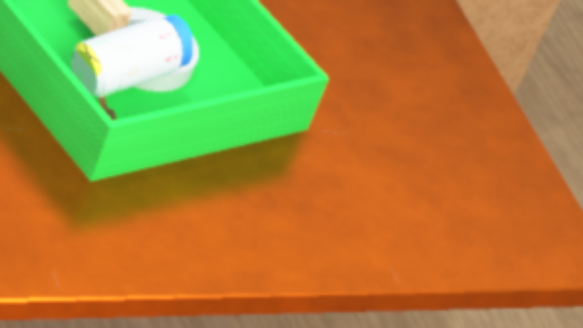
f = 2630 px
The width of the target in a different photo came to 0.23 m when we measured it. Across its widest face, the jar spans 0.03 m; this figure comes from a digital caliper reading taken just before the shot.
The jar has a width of 0.03 m.
